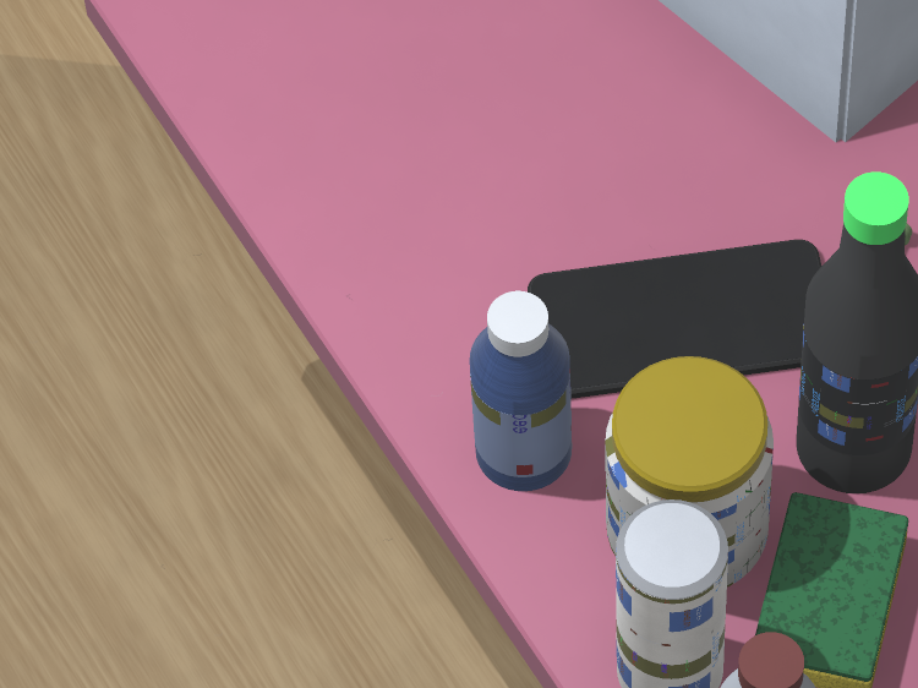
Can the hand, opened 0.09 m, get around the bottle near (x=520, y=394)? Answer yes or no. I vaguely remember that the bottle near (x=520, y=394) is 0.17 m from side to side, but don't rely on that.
yes
